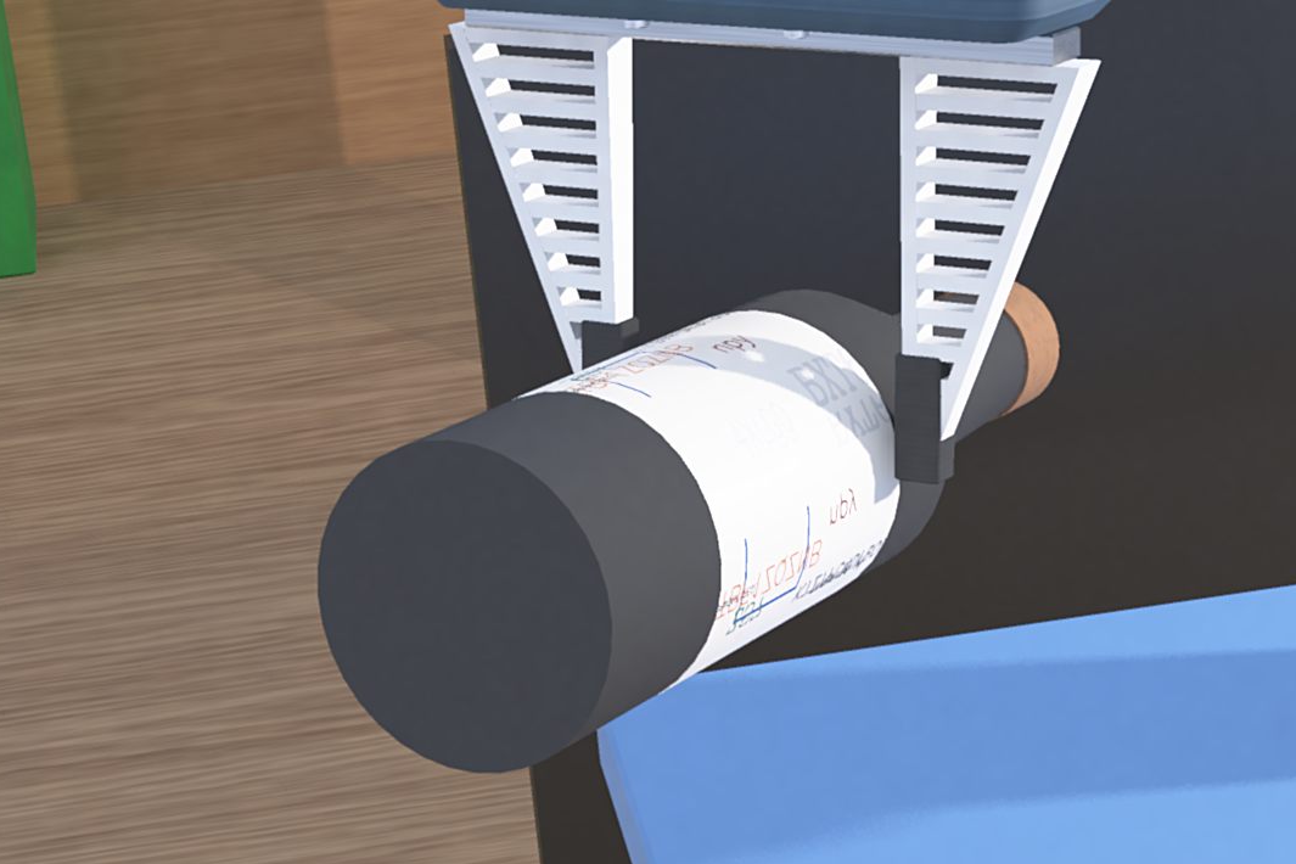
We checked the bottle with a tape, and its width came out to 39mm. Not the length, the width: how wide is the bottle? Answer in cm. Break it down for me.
Real span ≈ 3.9 cm, as given
Answer: 3.9 cm
